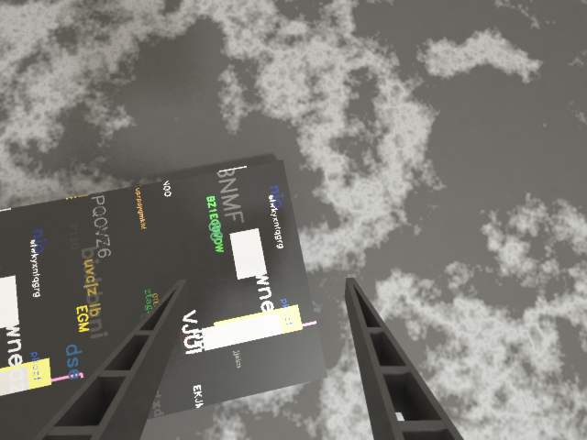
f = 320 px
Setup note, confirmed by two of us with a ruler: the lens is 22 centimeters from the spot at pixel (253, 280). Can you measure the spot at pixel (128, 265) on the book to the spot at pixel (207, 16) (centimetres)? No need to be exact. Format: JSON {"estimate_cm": 22}
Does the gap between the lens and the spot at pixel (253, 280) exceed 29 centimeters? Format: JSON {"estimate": false}
